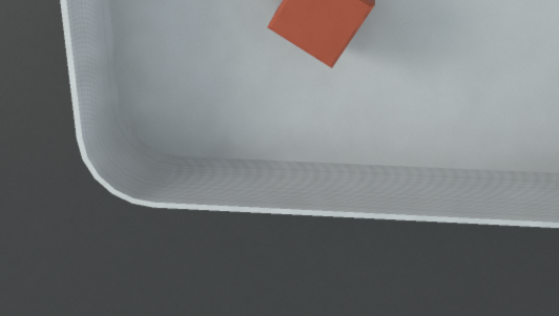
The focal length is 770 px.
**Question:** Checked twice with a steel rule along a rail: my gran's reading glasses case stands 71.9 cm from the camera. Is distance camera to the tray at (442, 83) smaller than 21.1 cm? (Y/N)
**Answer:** N

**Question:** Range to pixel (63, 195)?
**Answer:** The range from the camera to pixel (63, 195) is 35.9 cm.

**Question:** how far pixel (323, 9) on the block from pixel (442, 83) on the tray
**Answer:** Measured in 3D, the distance from pixel (323, 9) on the block to pixel (442, 83) on the tray is 6.6 cm.

